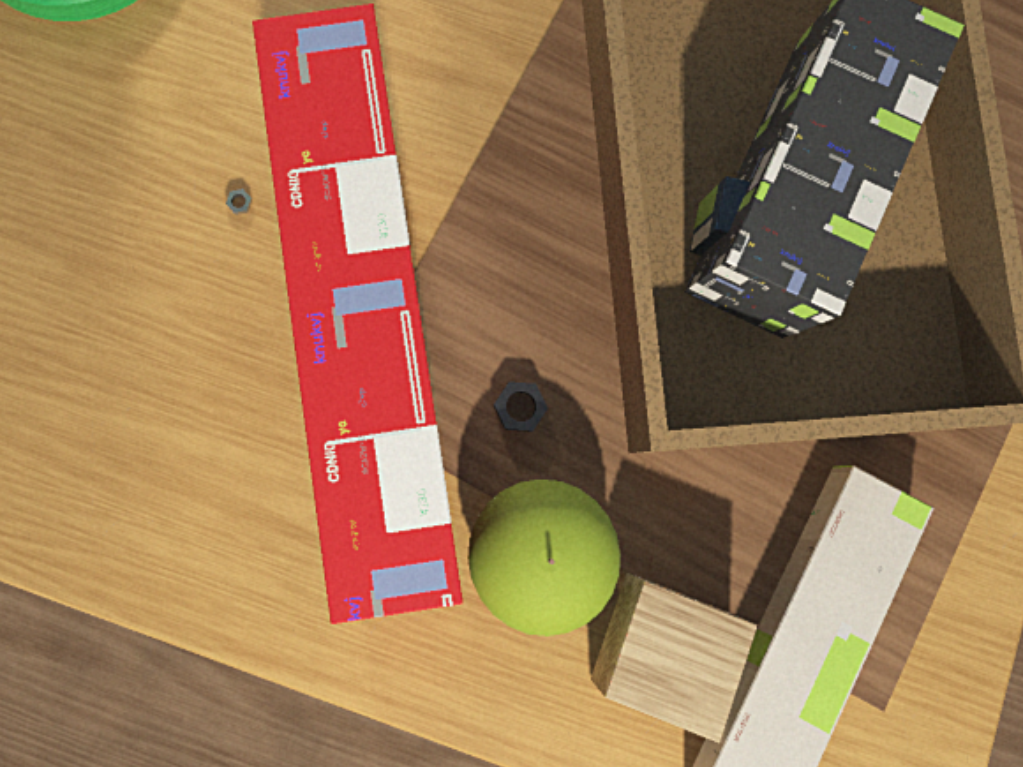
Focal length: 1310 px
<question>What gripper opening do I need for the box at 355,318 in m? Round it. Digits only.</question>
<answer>0.05</answer>
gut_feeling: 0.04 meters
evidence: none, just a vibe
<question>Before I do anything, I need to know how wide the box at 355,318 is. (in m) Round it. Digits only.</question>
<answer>0.05</answer>
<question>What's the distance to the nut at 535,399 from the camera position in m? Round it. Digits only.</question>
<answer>0.72</answer>
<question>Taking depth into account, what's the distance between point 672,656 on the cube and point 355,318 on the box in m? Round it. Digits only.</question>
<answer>0.25</answer>
